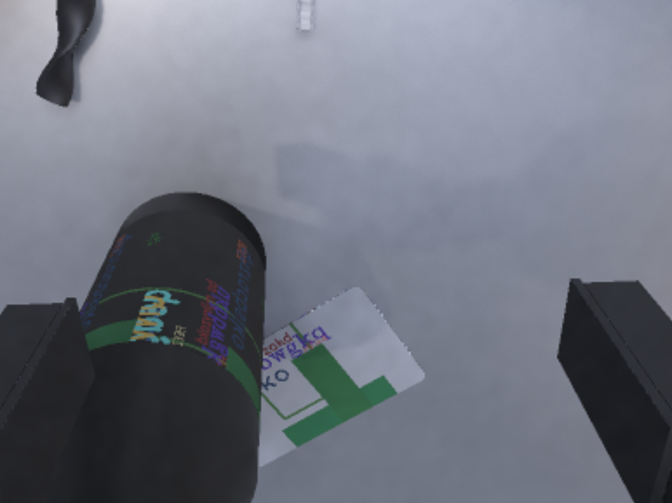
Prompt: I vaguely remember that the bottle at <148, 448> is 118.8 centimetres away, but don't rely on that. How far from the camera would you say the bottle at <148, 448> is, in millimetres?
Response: 134

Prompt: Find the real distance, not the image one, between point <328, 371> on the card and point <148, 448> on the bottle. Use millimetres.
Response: 141

